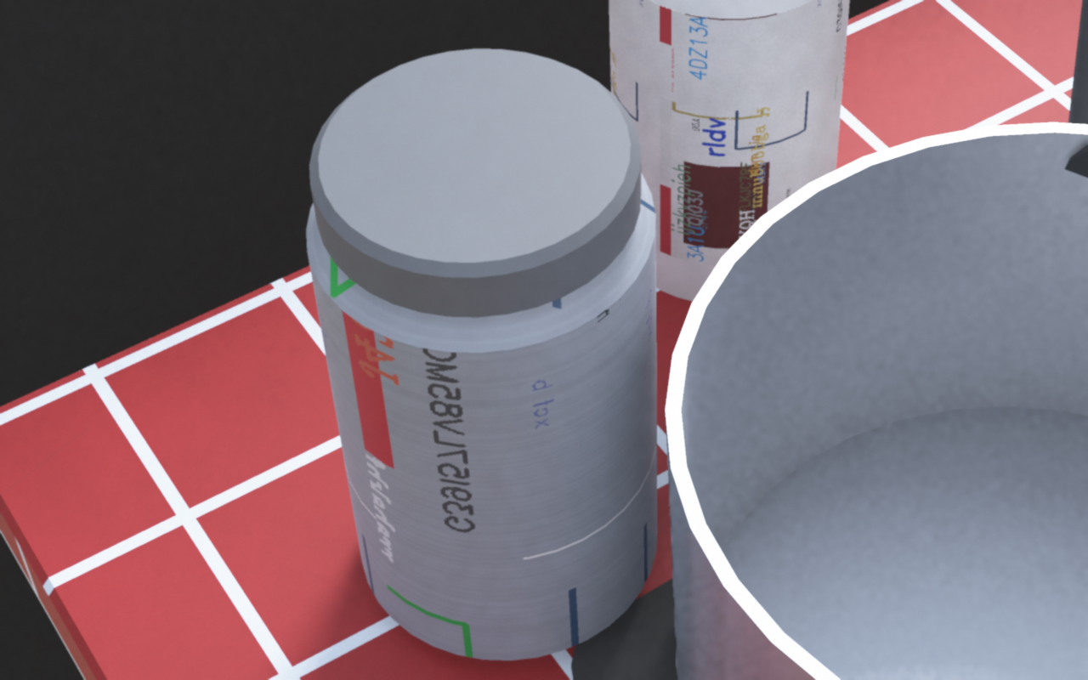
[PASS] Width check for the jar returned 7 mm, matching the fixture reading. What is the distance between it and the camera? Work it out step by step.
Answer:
7 mm can't be right, so I'll go by the picture.
Real size ≈ 6.9 cm
Edge pixels: (325, 355), (655, 354)
Apparent size = √((655 − 325)² + (355 − 354)²) = 330 px
Focal length ≈ 2150 px
Distance from the camera = focal length × real size / apparent size = 2150 × 6.9 / 330 = 45.0 cm
